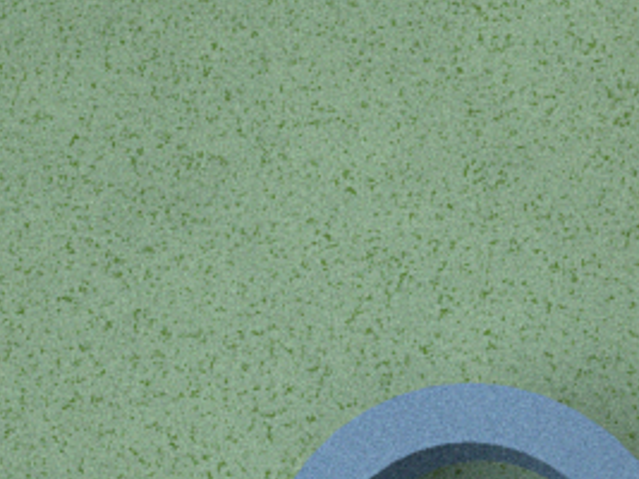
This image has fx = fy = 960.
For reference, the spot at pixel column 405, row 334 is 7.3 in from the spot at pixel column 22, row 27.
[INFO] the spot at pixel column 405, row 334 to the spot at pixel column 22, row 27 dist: 7.3 in.
